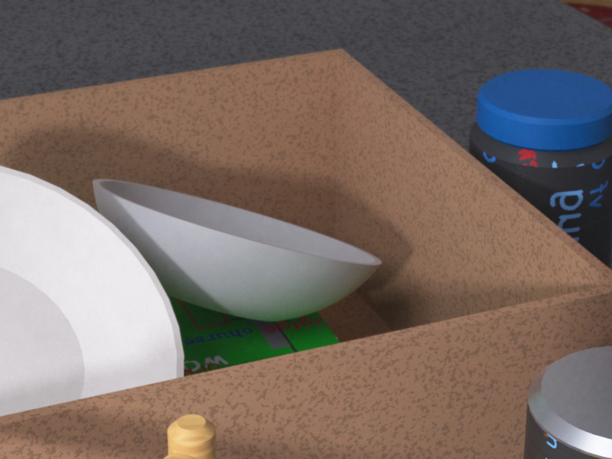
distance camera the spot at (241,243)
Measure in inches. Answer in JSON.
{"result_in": 26.7}

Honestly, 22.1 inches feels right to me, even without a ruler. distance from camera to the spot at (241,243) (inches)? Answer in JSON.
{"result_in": 26.7}

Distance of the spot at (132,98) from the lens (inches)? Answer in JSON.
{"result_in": 31}

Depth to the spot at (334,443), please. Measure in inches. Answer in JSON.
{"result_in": 23.2}

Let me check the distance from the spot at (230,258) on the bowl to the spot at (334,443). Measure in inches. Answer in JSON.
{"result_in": 4.7}

